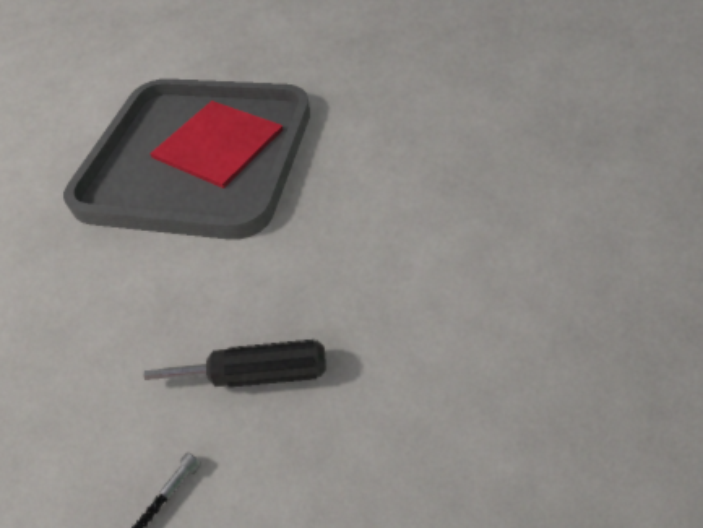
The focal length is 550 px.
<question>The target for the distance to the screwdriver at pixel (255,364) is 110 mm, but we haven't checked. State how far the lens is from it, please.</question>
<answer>Approximately 267 mm</answer>
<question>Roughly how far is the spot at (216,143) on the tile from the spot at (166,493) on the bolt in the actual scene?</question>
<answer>Approximately 242 mm</answer>
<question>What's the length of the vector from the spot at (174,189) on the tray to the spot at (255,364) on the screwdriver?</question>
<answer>Approximately 163 mm</answer>
